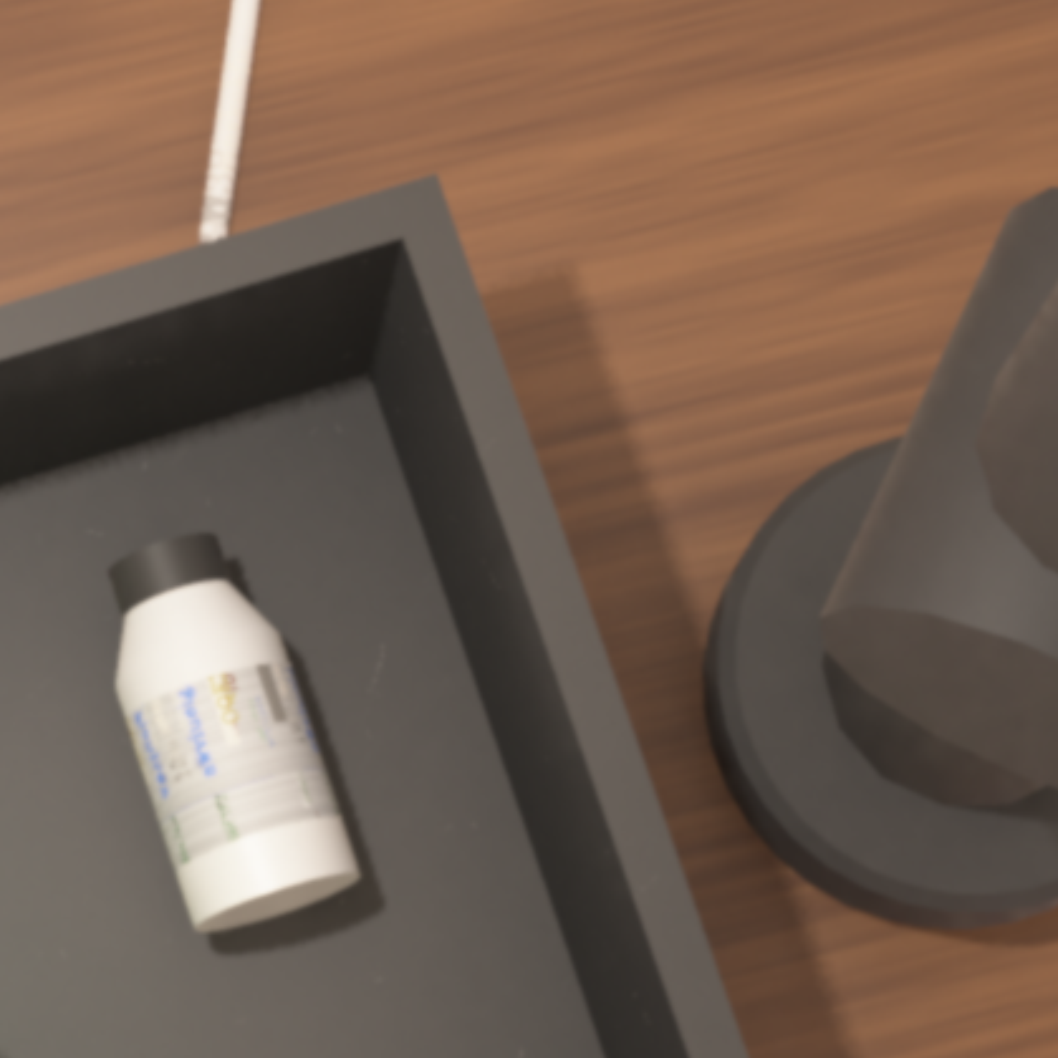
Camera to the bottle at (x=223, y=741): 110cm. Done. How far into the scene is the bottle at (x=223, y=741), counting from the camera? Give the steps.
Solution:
Distance = 110.0 cm (your figure)
No estimate is needed, so the answer is 110.0 cm.
